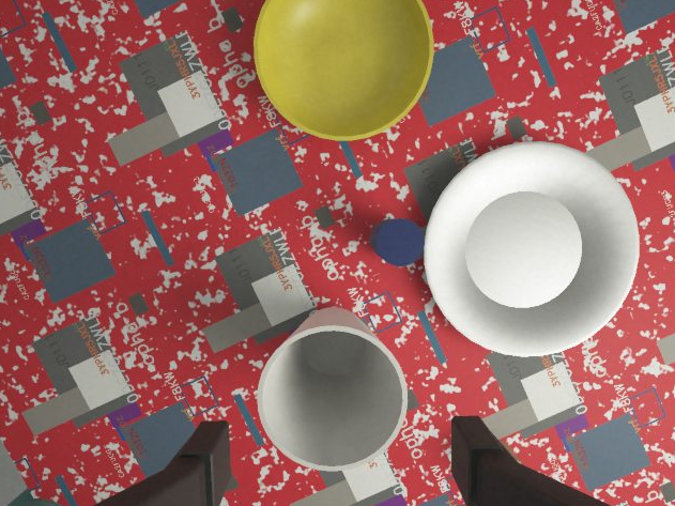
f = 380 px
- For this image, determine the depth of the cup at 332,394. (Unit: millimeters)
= 294
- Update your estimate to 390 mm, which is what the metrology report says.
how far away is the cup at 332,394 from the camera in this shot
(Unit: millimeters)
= 390
